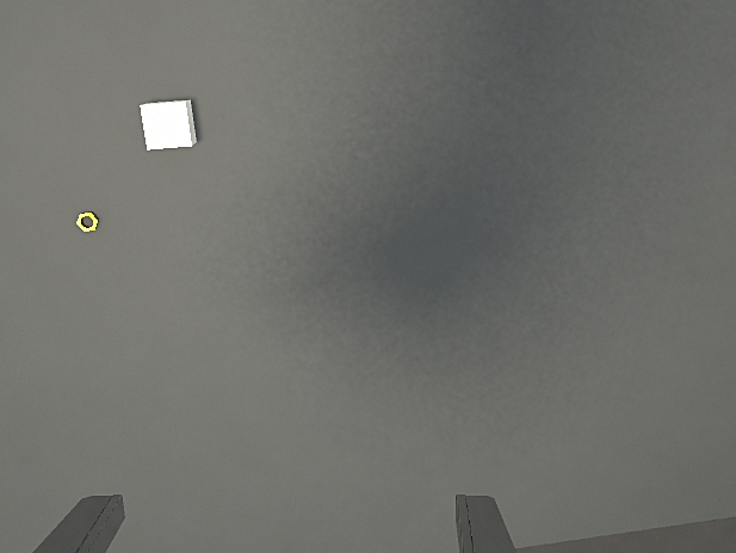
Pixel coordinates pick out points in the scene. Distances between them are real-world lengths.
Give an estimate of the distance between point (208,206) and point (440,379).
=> 17.5 cm
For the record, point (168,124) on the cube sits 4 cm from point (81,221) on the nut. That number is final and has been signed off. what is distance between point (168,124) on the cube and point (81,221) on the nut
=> 4 cm
